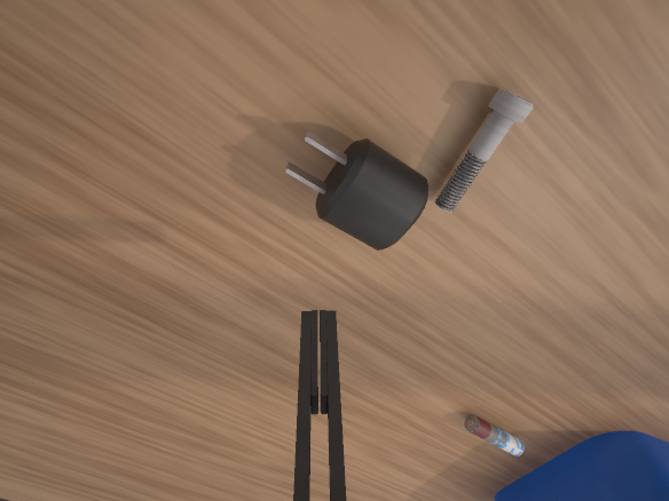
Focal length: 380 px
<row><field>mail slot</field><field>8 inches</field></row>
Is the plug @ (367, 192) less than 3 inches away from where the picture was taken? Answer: No
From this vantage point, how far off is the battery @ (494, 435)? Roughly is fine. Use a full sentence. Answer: The z-distance from the camera to the battery @ (494, 435) is 9 inches.
